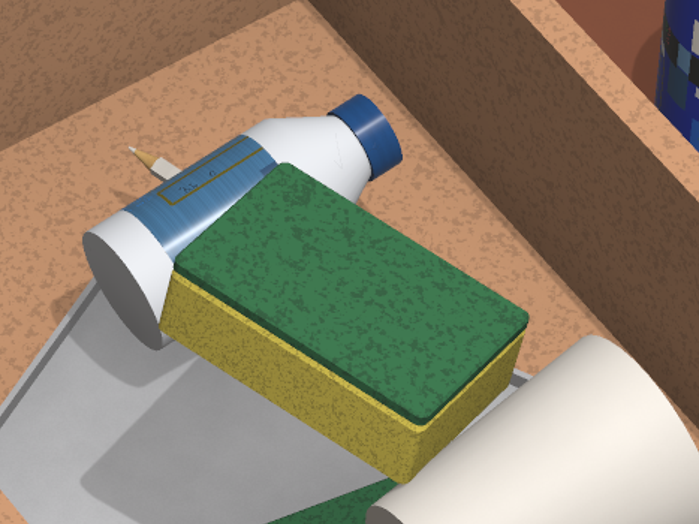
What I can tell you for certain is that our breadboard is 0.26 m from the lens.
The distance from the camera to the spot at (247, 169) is 2.37 m.
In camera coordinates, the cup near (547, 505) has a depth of 2.24 m.
